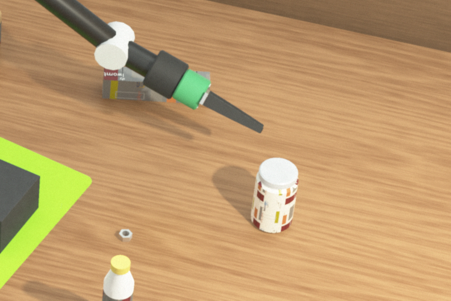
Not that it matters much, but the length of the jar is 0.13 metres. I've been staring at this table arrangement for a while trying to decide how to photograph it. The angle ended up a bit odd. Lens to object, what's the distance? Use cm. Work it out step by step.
True size = 13.0 cm, as given
Opposite edges: (269, 232), (280, 158)
Apparent size = √((280 − 269)² + (232 − 158)²) = 75 px
Focal length ≈ 2260 px
Depth = focal length × true size ÷ apparent size = 2260 × 13.0 ÷ 75 = 391.7 cm
